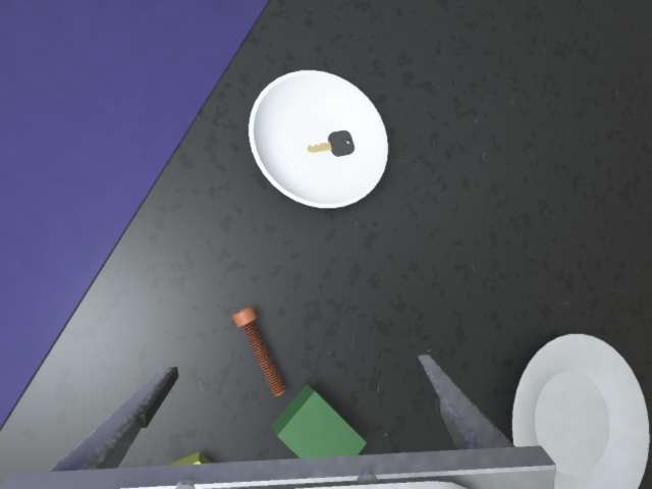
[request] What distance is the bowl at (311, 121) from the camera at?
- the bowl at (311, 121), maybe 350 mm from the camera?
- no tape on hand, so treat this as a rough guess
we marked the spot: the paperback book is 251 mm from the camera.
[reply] 314 mm
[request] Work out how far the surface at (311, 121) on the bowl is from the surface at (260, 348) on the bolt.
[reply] 186 mm
